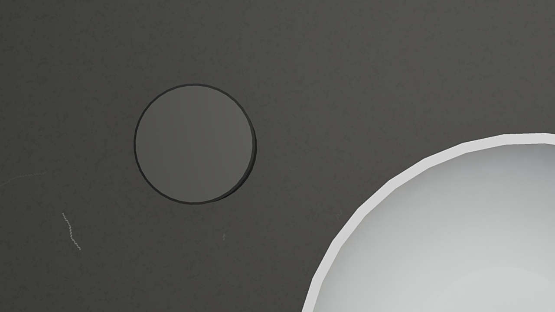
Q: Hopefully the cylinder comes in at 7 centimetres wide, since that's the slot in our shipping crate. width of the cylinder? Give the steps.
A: Distance from the camera: about 32.4 cm
Endpoints: (138, 167), (251, 121)
Size in pixels = sqrt((251 - 138)^2 + (167 - 121)^2) = 122 px
Focal length: about 1040 px
True size = distance from the camera * size in pixels / focal length = 32.4 * 122 / 1040 = 3.8 cm
